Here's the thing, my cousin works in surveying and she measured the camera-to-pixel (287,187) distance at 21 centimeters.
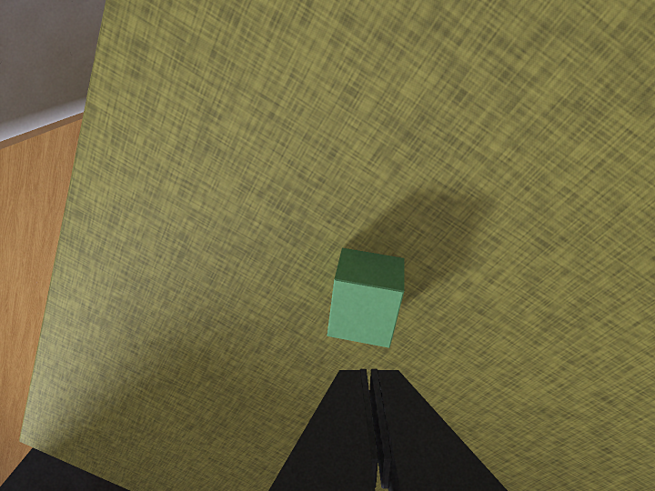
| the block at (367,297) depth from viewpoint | 20 centimeters |
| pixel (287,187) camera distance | 21 centimeters |
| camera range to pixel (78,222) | 25 centimeters |
